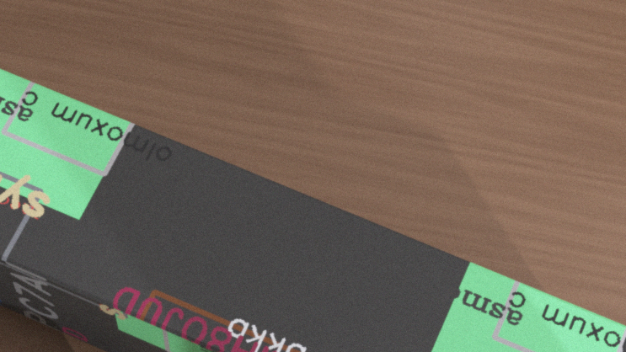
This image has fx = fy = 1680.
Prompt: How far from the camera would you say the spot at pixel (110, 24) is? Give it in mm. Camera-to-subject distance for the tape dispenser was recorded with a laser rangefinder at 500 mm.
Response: 462 mm

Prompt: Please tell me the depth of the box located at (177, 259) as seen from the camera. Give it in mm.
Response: 392 mm

